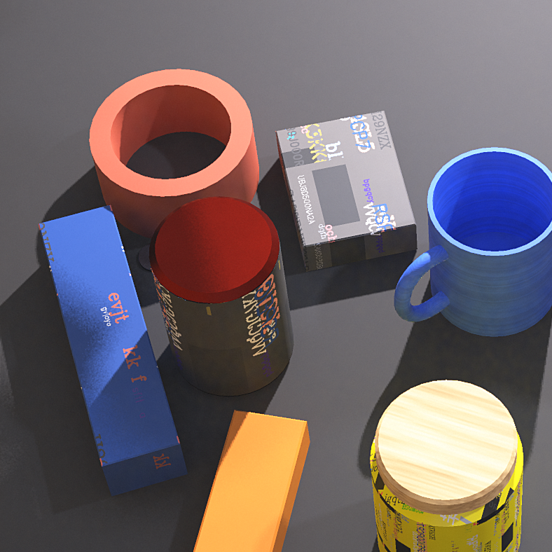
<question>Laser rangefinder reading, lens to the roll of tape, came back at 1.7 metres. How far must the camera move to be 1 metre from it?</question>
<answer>0.7 metres</answer>
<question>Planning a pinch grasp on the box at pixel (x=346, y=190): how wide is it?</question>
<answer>~0.1 metres</answer>
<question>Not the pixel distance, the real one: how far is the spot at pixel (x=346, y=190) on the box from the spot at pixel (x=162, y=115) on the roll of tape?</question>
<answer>~0.2 metres</answer>
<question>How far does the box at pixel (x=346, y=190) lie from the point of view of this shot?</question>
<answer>~1.6 metres</answer>
